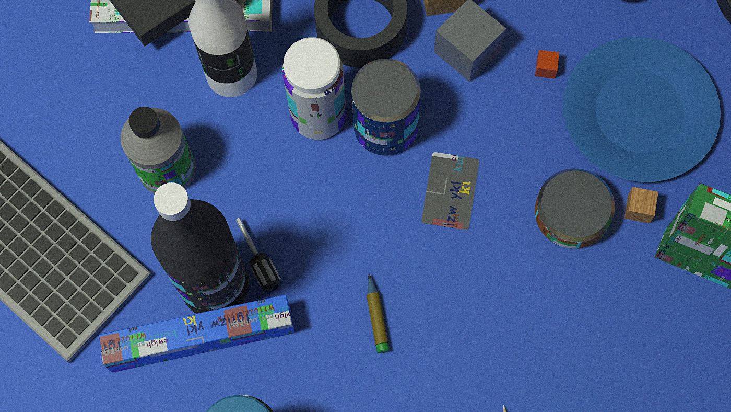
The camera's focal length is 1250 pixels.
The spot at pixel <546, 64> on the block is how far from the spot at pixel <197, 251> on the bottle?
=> Straight-line distance, the spot at pixel <197, 251> on the bottle to the spot at pixel <546, 64> on the block: 49.5 cm.
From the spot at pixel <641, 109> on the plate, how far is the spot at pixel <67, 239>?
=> From the spot at pixel <641, 109> on the plate to the spot at pixel <67, 239> it is 66.6 cm.
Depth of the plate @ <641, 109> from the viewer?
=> Relative to the camera, the plate @ <641, 109> sits at a depth of 143.5 cm.
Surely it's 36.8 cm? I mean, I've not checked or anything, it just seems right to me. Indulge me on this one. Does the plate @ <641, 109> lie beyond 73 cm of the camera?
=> Yes.
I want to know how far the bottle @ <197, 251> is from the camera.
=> The z-distance from the camera to the bottle @ <197, 251> is 117.1 cm.
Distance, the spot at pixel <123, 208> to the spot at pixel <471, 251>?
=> The direct distance between the spot at pixel <123, 208> and the spot at pixel <471, 251> works out to 39.5 cm.
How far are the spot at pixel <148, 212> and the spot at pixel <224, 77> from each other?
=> The direct distance between the spot at pixel <148, 212> and the spot at pixel <224, 77> works out to 17.5 cm.
